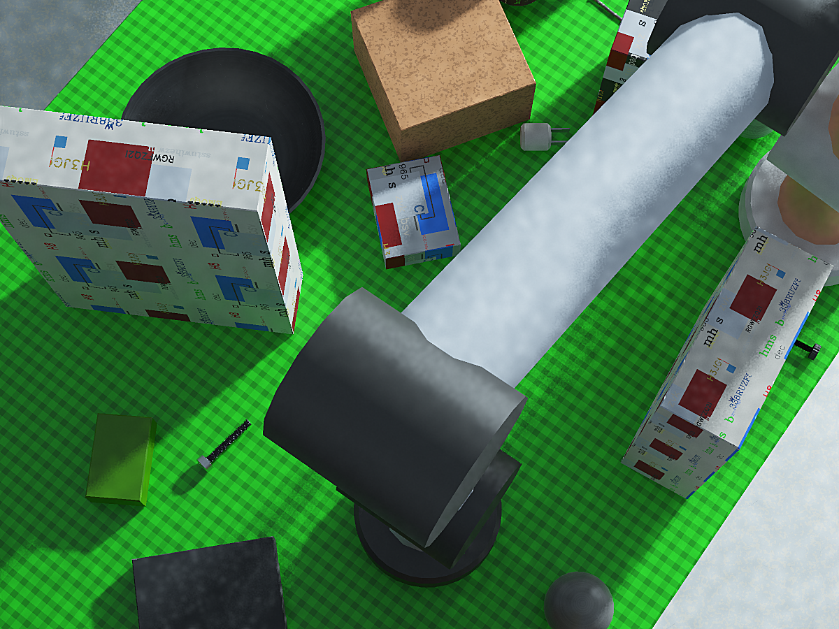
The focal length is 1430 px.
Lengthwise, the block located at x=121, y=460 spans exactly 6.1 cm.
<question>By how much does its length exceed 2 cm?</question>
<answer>That comes to 4.1 cm.</answer>
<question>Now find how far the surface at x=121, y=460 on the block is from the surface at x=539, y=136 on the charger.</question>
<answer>Straight line: 38 cm.</answer>
